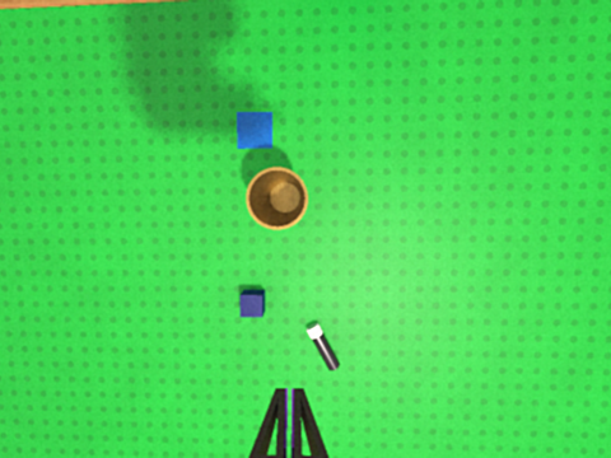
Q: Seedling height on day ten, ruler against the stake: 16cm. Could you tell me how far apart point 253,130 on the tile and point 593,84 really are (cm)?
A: About 43.5 cm
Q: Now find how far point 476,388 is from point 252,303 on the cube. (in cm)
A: About 33.3 cm
